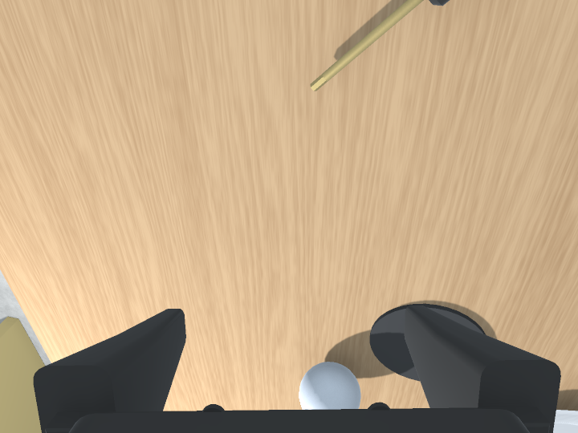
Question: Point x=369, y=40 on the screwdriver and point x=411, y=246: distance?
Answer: about 0.152 m

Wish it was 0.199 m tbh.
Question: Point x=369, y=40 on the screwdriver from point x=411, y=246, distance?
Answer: about 0.152 m

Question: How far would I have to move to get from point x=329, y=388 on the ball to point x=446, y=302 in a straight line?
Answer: about 0.126 m

